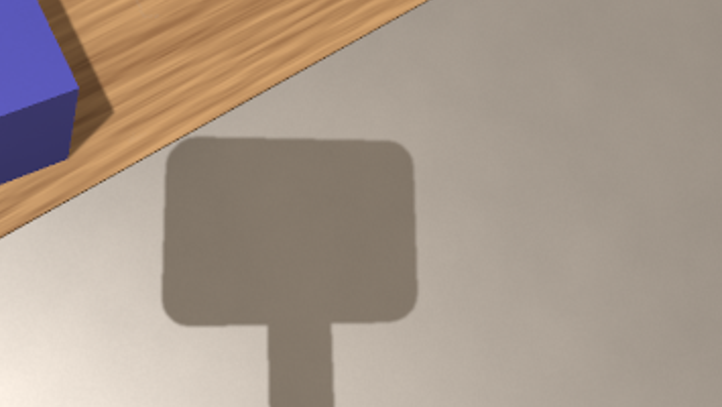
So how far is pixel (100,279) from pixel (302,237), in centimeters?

5

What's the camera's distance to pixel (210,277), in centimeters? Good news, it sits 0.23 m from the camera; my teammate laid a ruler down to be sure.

23

